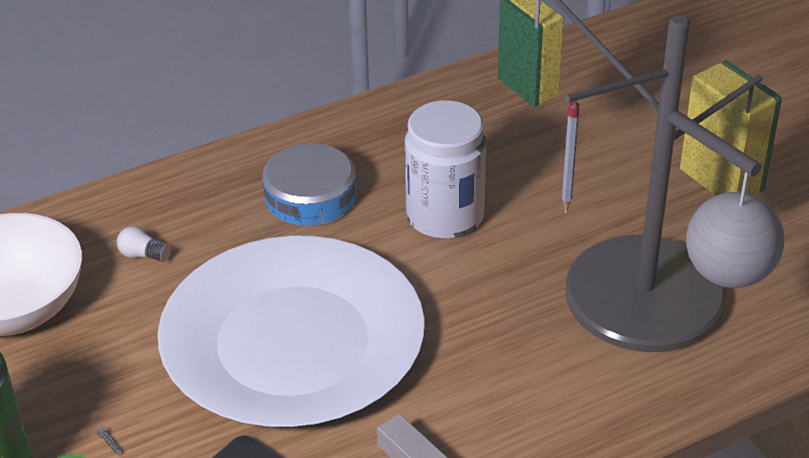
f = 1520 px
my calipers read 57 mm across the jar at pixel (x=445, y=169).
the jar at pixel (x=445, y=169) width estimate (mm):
57
